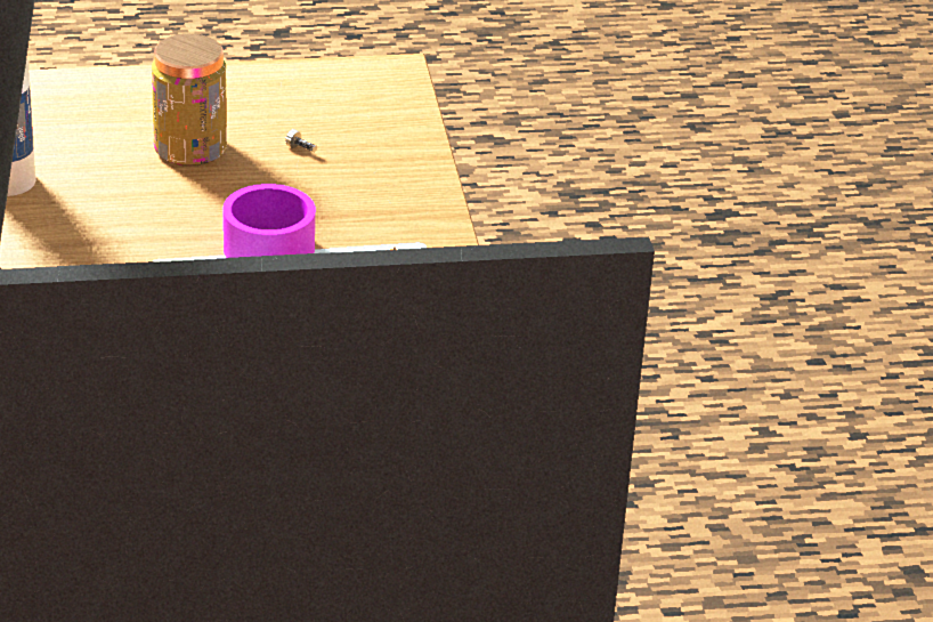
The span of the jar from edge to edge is 0.08 meters.
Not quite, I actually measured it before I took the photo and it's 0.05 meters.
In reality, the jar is 0.05 meters wide.
